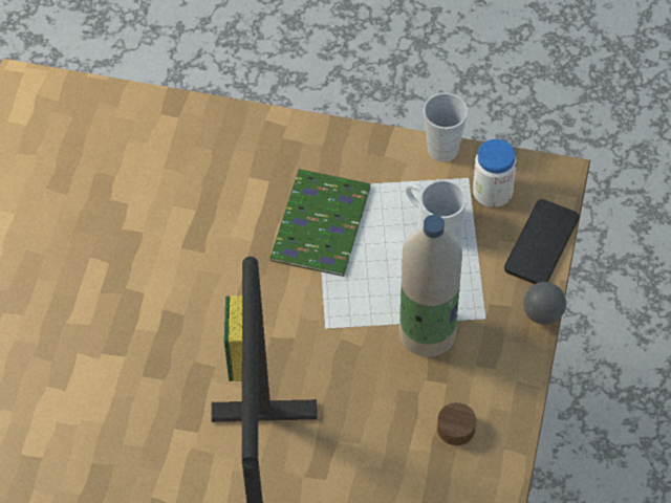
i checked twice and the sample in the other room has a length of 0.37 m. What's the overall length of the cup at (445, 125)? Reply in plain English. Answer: It comes to about 0.12 m.
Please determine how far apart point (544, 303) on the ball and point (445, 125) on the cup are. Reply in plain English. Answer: Estimated: 0.39 m.
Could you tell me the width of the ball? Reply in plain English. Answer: Just about 0.06 m.
